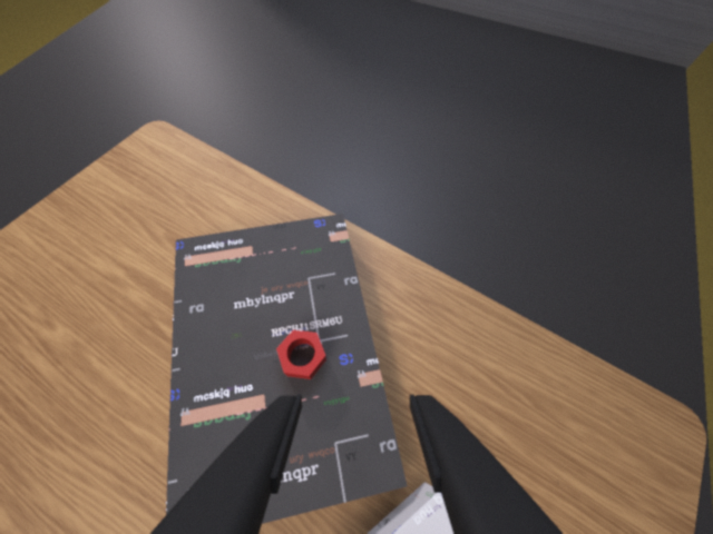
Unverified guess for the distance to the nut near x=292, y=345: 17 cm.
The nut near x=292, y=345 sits 20.8 cm from the camera.
